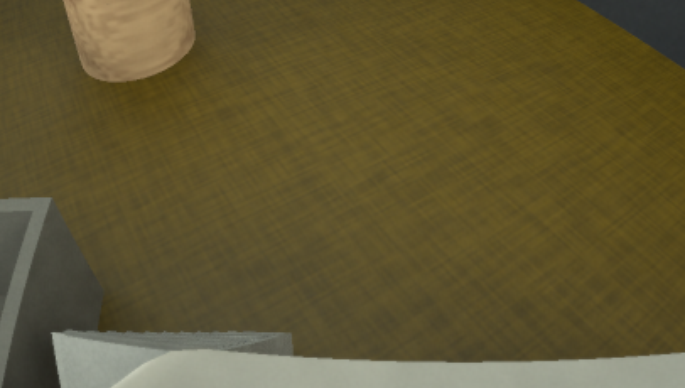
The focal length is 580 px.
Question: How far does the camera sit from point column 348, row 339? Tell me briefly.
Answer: Maybe 14.3cm.

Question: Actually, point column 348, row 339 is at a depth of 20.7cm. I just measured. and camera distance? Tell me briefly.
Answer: That's given as 20.7cm.

